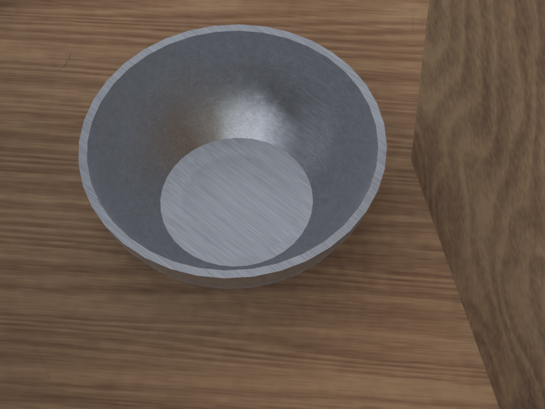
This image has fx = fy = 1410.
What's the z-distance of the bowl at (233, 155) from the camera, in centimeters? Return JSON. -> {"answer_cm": 53.8}
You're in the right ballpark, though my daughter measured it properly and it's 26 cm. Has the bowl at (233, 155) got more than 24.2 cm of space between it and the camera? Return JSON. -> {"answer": true}
